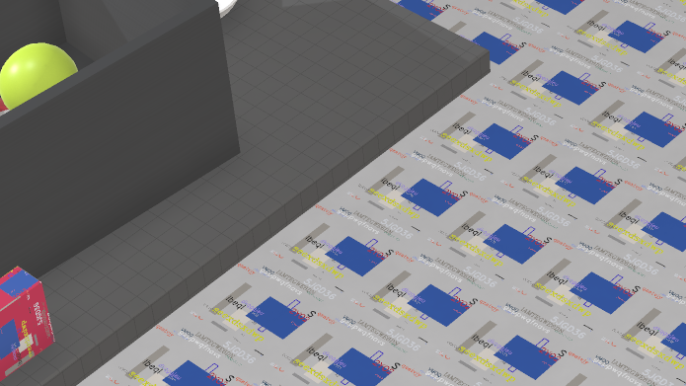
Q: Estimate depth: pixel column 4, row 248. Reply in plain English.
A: In camera coordinates, pixel column 4, row 248 has a depth of 2.03 metres.
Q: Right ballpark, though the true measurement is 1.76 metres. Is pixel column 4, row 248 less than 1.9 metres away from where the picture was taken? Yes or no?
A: Yes.
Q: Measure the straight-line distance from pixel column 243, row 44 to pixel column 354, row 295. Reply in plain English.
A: The straight-line distance between pixel column 243, row 44 and pixel column 354, row 295 is 0.84 metres.
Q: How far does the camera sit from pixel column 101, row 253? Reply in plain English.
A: The camera sees pixel column 101, row 253 at a depth of 1.81 metres.
